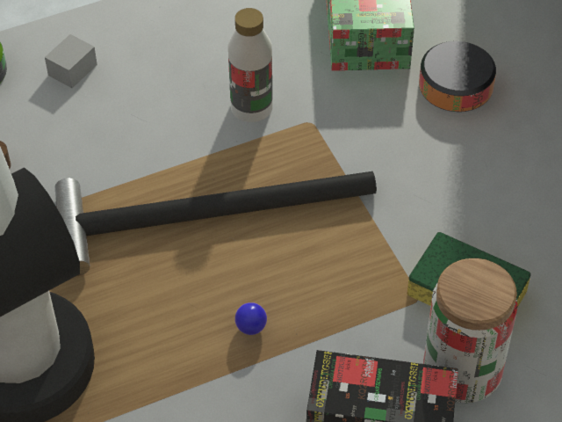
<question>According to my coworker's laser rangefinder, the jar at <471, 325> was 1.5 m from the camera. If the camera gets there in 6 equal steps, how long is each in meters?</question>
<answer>0.25</answer>
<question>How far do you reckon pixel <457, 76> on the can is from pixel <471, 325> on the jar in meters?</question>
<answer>0.49</answer>
